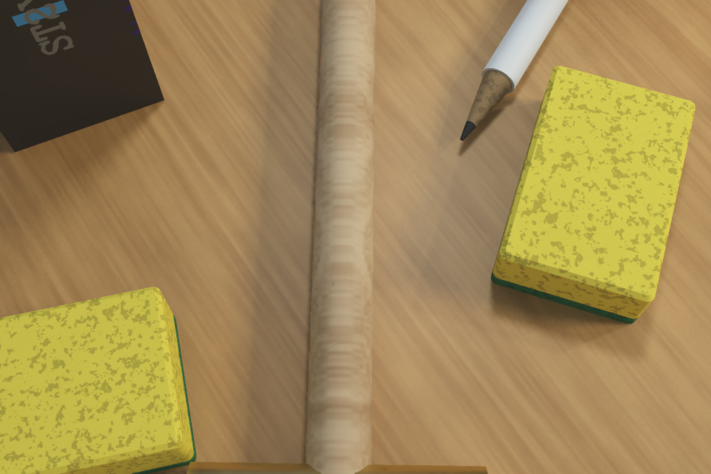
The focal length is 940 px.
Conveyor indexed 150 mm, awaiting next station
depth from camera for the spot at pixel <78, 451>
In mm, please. 335 mm
